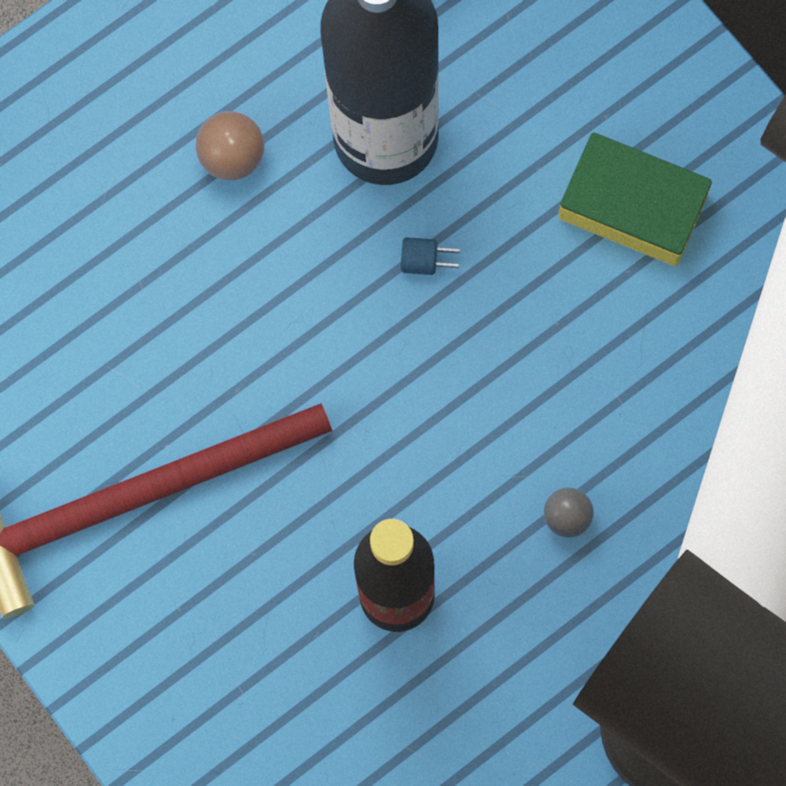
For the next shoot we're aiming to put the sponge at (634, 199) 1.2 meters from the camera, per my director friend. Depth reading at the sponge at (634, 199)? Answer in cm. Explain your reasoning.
Actual size ≈ 7.6 cm
Edge pixels: (616, 242), (651, 155)
Apparent size = √((651 − 616)² + (242 − 155)²) = 94 px
Focal length ≈ 2500 px
Distance from the camera = focal length × actual size ÷ apparent size = 2500 × 7.6 ÷ 94 = 202.1 cm
